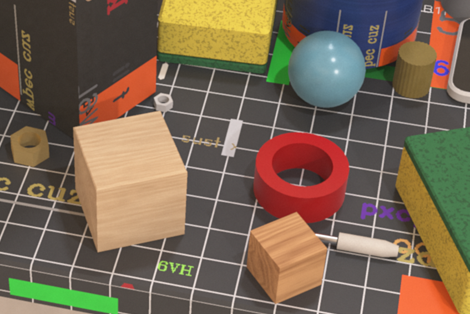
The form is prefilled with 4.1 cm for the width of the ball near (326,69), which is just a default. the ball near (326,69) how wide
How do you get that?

Distance from the camera ≈ 73.3 cm
Edge pixels: (292, 86), (360, 52)
Span in the image = √((360 − 292)² + (86 − 52)²) = 76 px
Focal length ≈ 1330 px
Real span = distance from the camera × span in the image / focal length = 73.3 × 76 / 1330 = 4.2 cm
